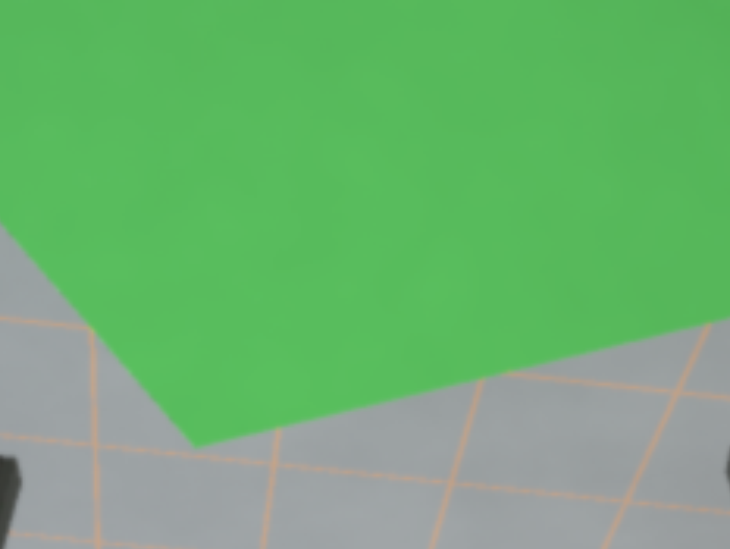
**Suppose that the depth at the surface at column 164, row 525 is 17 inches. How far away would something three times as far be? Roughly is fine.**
That would be 51 inches.

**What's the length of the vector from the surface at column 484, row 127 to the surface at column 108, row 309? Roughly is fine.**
The straight-line distance between the surface at column 484, row 127 and the surface at column 108, row 309 is 4 inches.

